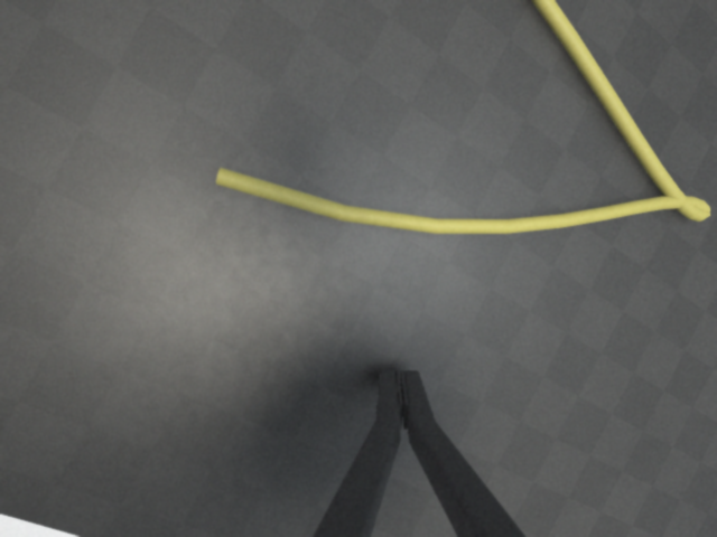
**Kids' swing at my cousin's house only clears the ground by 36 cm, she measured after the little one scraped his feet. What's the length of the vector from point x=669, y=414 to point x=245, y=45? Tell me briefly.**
~21.7 cm

